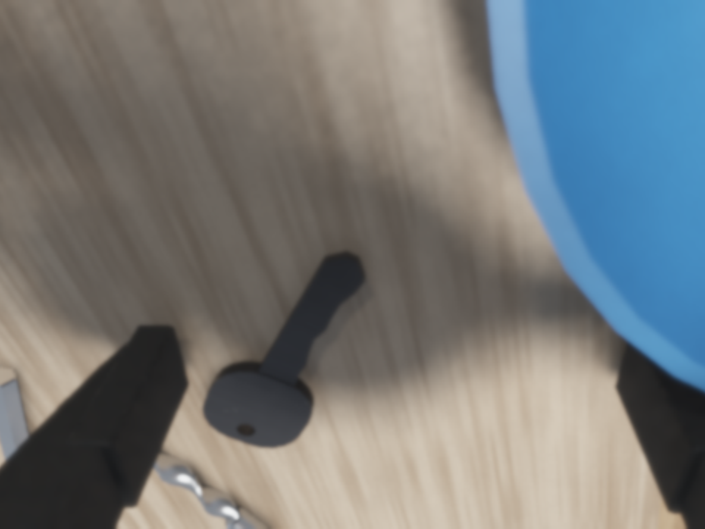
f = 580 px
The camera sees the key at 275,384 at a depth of 117 mm.
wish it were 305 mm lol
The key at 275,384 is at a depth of 117 mm.
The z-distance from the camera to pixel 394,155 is 90 mm.
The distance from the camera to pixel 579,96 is 63 mm.
